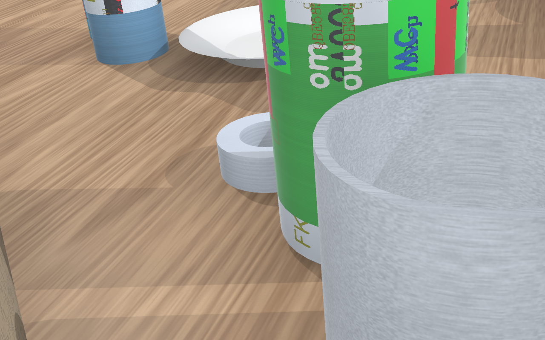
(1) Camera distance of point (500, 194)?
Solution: I'd estimate 19.9 cm.
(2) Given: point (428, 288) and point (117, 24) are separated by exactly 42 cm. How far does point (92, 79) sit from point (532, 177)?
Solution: 37.3 cm
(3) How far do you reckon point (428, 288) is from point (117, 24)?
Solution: According to the information above, 42 cm.
